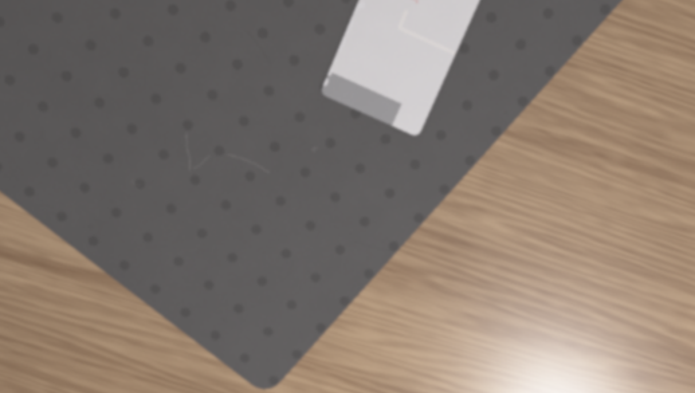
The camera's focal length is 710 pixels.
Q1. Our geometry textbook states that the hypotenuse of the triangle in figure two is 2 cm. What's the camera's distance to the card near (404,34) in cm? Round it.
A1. Its depth is about 35 cm.

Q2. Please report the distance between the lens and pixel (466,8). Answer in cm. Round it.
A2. Close to 35 cm.

